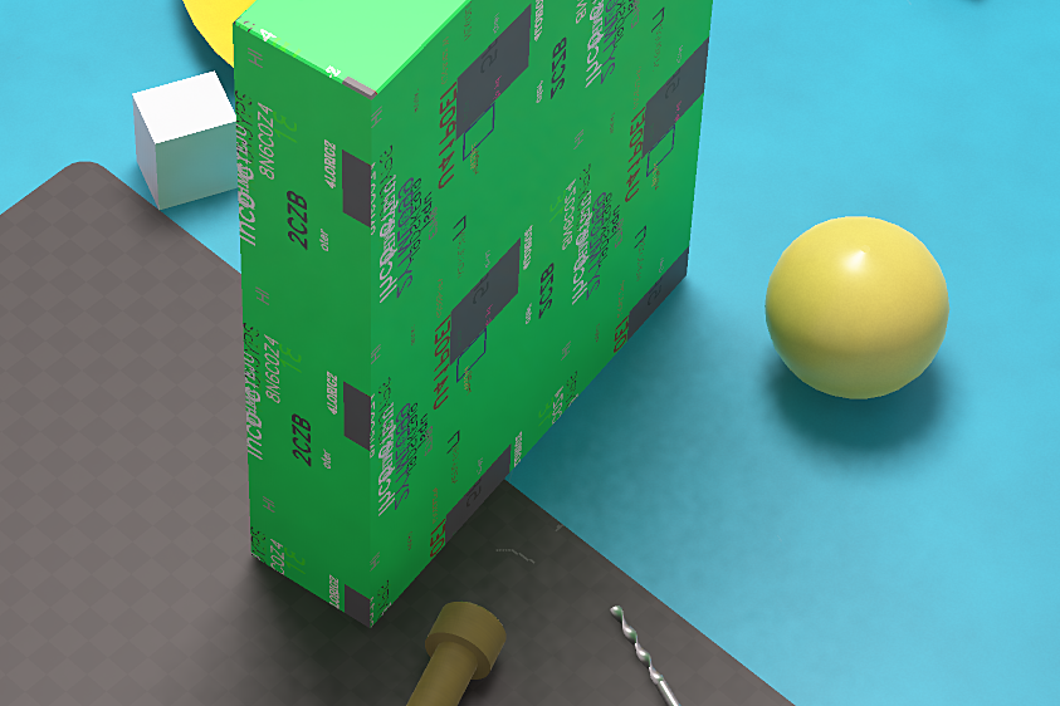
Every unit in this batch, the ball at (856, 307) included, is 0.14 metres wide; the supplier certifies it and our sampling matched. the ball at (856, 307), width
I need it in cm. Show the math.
Physical size = 14.0 cm (from the question)
There's nothing to calculate: the width is 14.0 cm.
